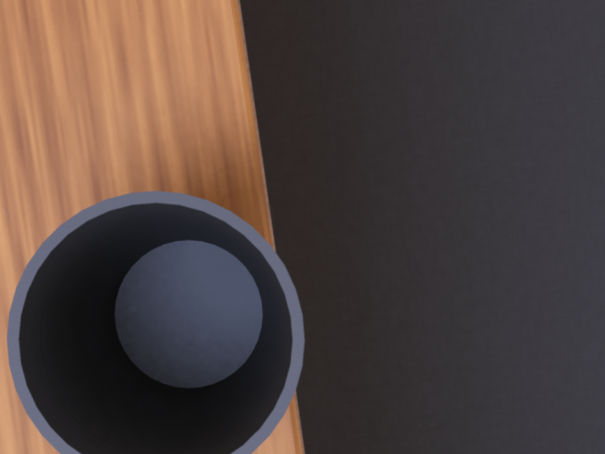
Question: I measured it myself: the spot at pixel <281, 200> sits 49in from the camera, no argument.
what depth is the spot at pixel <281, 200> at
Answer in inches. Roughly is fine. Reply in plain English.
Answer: Measured from the camera, the spot at pixel <281, 200> is 49in away.

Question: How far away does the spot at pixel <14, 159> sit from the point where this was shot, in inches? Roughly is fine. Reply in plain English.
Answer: The depth of the spot at pixel <14, 159> is 21in.

